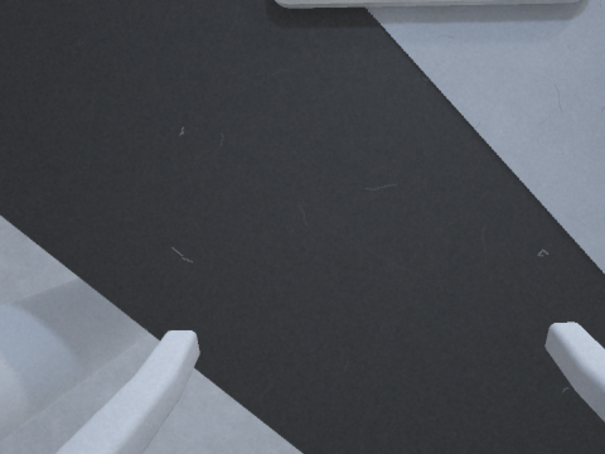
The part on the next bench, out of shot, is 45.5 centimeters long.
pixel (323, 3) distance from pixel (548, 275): 16.9 centimeters
